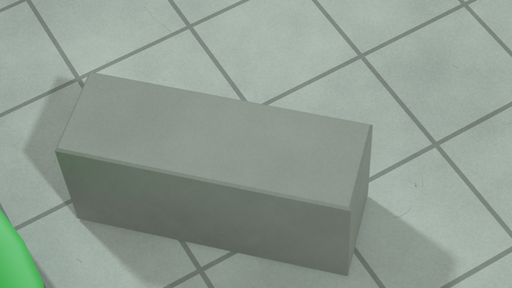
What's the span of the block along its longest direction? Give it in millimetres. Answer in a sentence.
The true length of the block, not its pixel size, is 101 mm.
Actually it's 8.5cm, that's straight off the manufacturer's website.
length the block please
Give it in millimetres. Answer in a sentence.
The true length of the block, not its pixel size, is 85 mm.
